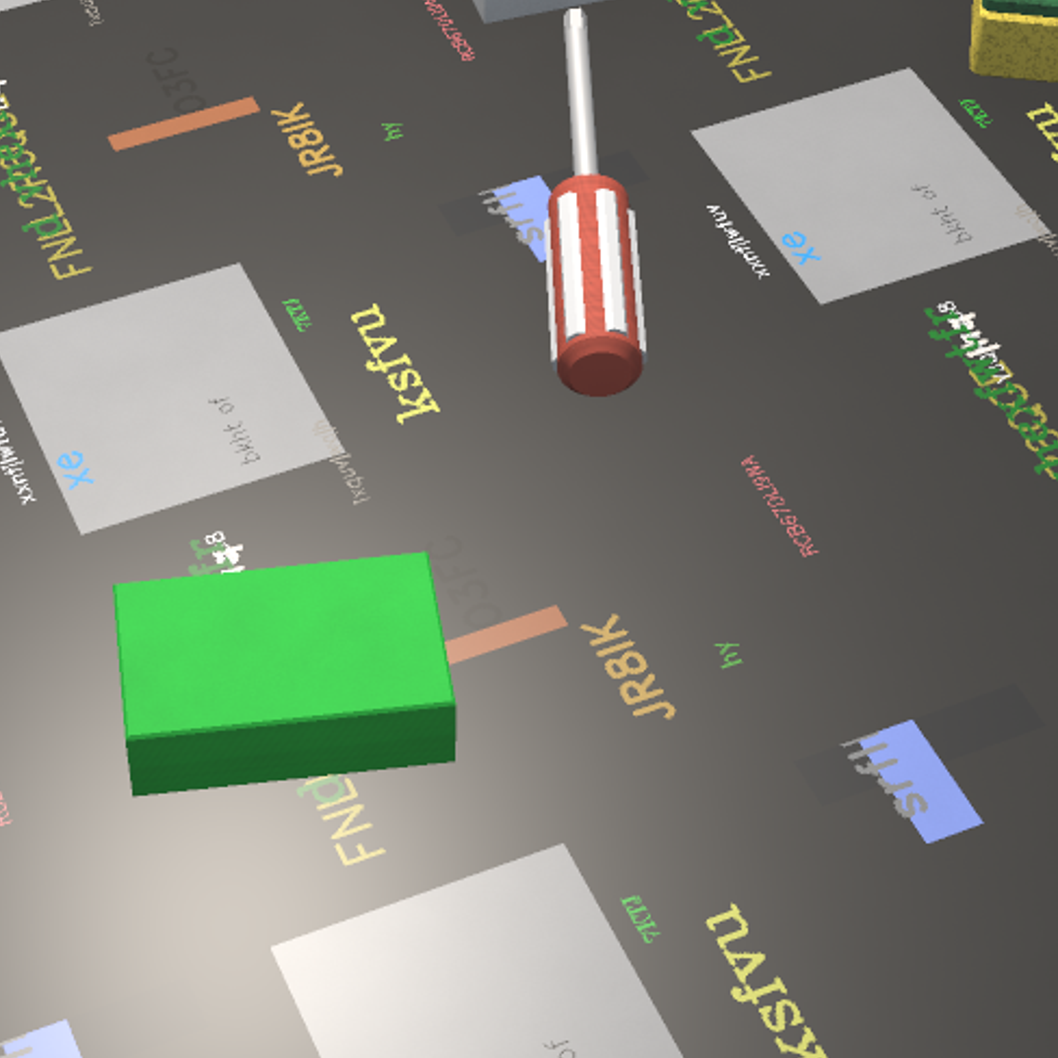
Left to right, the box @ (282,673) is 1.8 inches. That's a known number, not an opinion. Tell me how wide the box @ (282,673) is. 1.8 inches.
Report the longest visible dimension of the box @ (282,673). Roughly 2.7 inches.
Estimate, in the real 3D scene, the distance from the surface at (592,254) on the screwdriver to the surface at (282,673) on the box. Roughly 5.7 inches.
